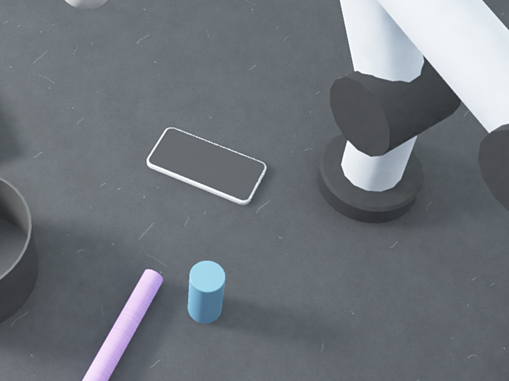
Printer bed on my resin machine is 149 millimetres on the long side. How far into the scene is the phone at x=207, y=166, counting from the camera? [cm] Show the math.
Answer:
Physical span: about 14.6 cm
Opposite edges: (156, 145), (257, 185)
Apparent span = sqrt((257 - 156)^2 + (185 - 145)^2) = 109 px
Focal length: about 890 px
Depth = focal length * physical span / apparent span = 890 * 14.6 / 109 = 119.2 cm
